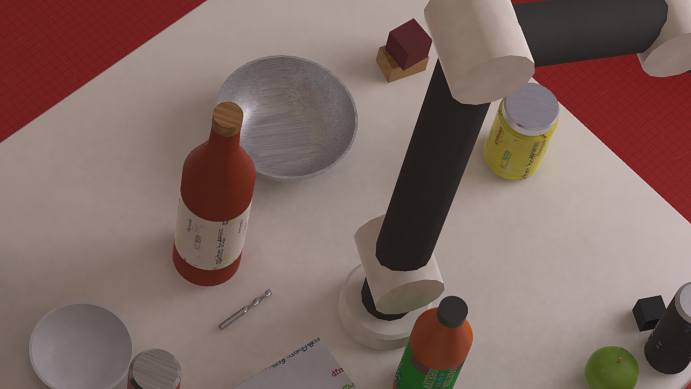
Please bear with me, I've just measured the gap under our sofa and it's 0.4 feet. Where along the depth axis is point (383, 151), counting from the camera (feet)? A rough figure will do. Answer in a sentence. Its depth is about 8 feet.
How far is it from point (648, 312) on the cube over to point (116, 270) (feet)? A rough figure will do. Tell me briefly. Around 2 feet.
